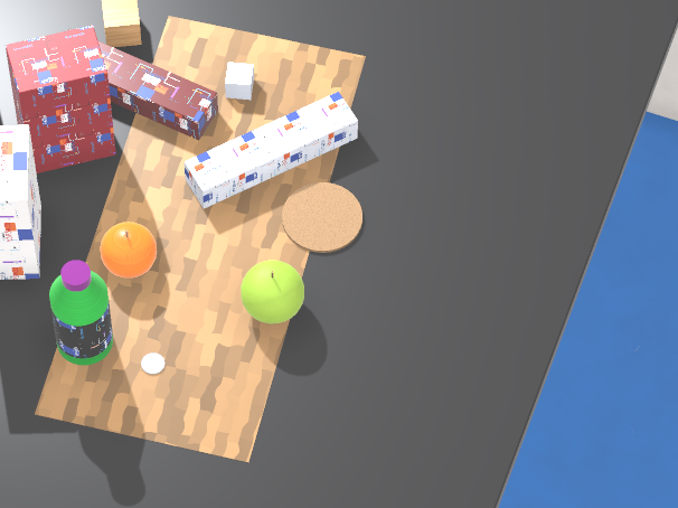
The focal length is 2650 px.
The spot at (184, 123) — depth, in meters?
2.93 m

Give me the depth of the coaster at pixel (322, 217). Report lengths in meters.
2.89 m

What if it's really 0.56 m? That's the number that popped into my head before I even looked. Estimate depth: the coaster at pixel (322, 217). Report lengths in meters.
2.89 m

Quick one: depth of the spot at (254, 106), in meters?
2.97 m

